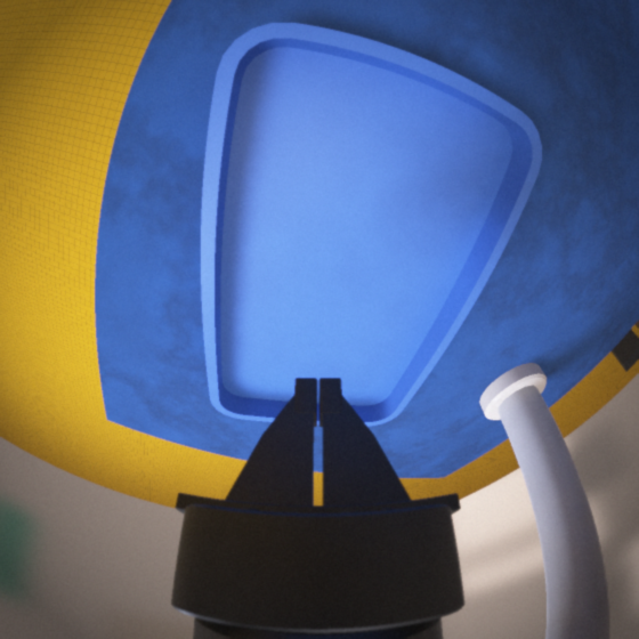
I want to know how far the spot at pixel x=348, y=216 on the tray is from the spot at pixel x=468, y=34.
Around 0.133 m.

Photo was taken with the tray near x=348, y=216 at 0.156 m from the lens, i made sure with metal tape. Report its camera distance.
0.156 m, going by the figure you gave.

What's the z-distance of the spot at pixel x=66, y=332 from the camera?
The camera is 1.047 m from the spot at pixel x=66, y=332.

